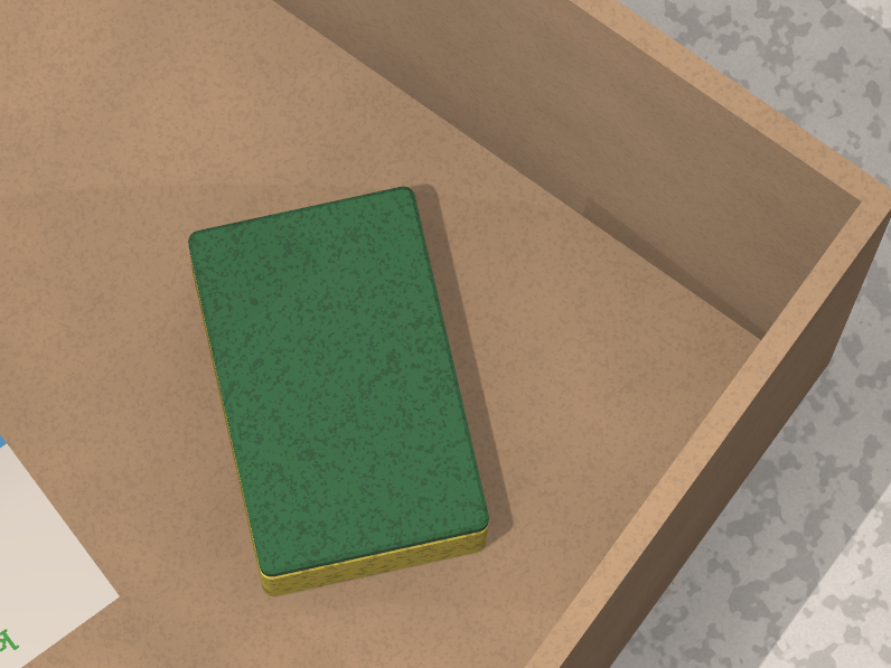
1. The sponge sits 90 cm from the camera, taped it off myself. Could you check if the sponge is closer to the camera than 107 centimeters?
yes
